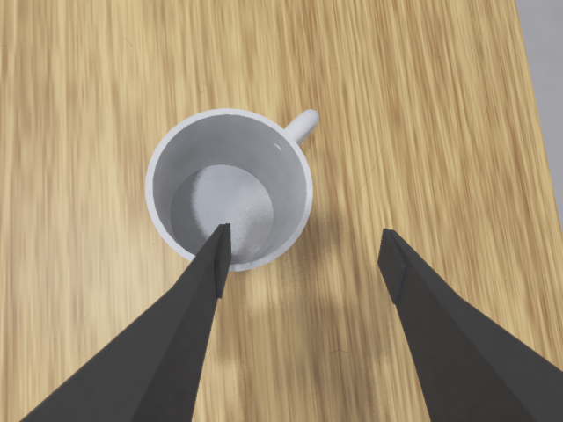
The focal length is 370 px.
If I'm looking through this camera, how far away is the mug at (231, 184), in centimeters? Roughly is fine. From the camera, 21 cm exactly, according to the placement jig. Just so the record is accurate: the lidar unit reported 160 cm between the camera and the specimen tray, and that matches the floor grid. 21 cm
